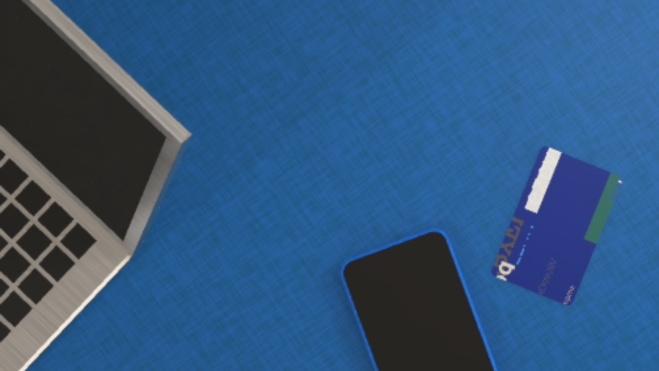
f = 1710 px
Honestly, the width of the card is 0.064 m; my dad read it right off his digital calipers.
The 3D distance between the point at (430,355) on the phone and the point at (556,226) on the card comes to 0.134 m.
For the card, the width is 0.064 m.
